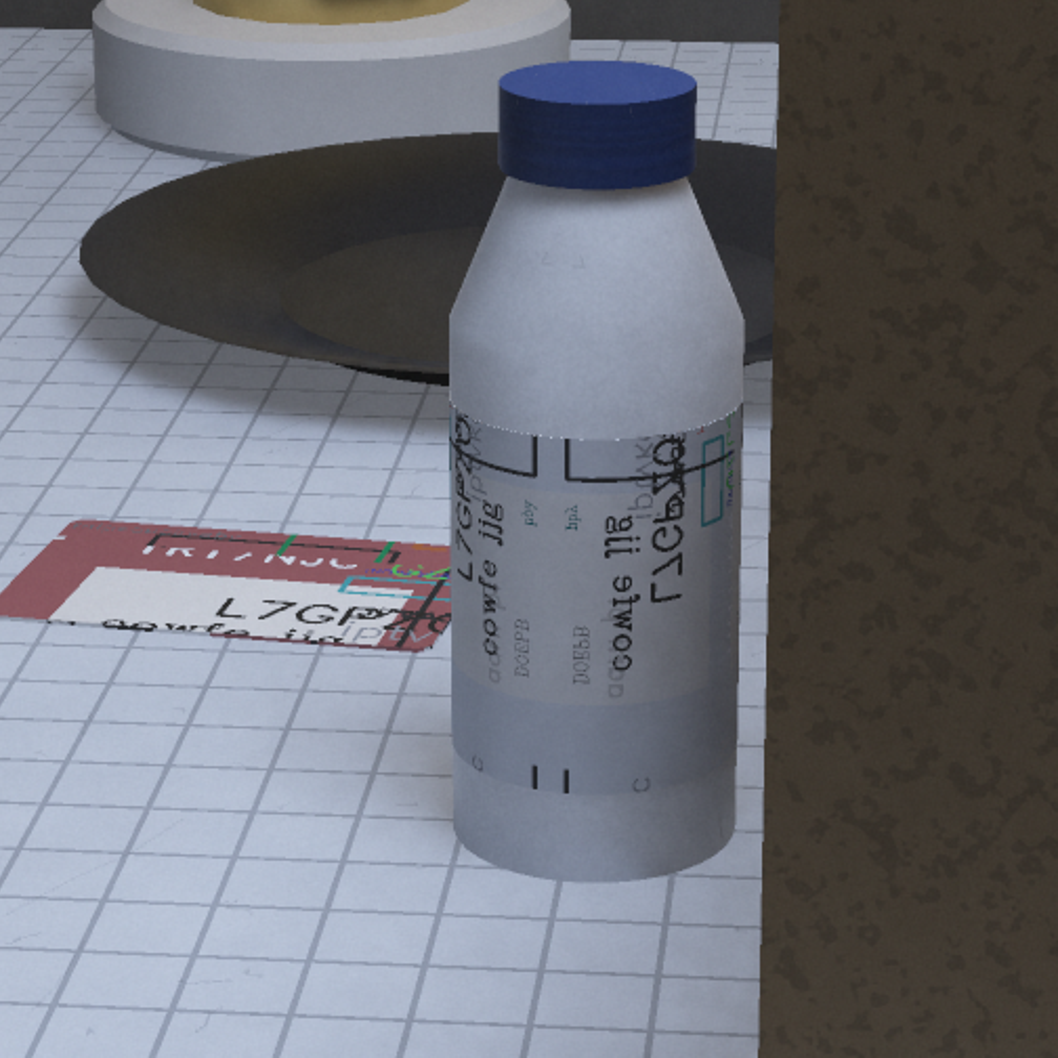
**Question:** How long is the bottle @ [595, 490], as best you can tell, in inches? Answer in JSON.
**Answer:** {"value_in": 5}

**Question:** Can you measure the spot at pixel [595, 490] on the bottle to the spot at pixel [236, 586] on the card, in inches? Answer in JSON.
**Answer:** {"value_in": 6.2}

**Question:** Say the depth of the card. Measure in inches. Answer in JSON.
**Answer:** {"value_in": 26.8}

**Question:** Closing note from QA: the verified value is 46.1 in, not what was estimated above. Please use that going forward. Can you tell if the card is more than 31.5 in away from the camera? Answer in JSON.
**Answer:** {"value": true}

